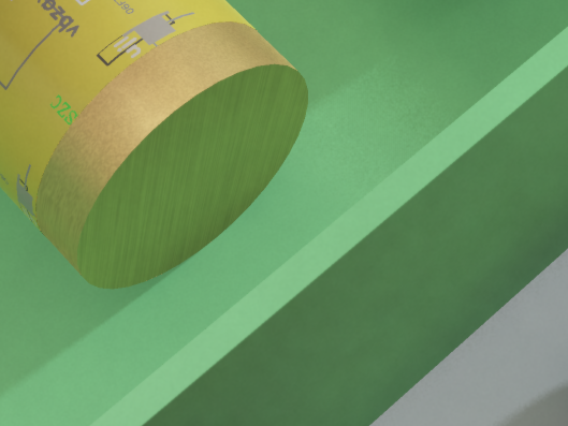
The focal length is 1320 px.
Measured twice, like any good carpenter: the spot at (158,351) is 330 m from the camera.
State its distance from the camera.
Roughly 334 millimetres. The 330 m figure must have the wrong number or unit.
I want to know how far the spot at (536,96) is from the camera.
228 millimetres
